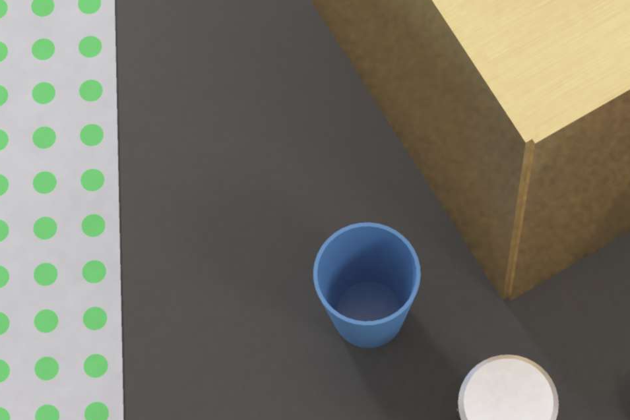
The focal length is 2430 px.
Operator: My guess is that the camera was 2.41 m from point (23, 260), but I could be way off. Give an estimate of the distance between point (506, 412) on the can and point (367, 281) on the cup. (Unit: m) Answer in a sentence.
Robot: As the crow flies, point (506, 412) on the can to point (367, 281) on the cup is 0.2 m.
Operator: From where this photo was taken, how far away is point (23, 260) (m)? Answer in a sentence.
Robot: The z-distance from the camera to point (23, 260) is 2.89 m.
